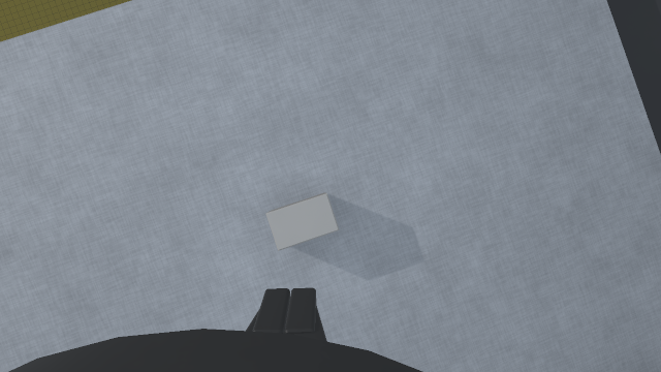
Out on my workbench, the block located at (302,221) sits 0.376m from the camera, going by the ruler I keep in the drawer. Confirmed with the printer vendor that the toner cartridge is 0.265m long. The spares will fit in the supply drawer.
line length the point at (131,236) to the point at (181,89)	0.197m.
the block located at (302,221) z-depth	0.376m.
